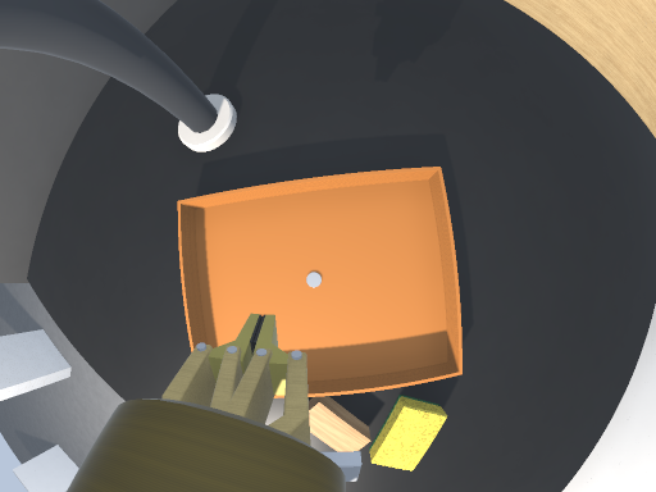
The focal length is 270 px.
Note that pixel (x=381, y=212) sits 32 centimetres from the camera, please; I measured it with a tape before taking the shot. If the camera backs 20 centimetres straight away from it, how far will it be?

52 centimetres

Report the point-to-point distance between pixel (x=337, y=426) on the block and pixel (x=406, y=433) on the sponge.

8.6 centimetres

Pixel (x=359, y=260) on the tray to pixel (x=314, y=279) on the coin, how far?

5.7 centimetres

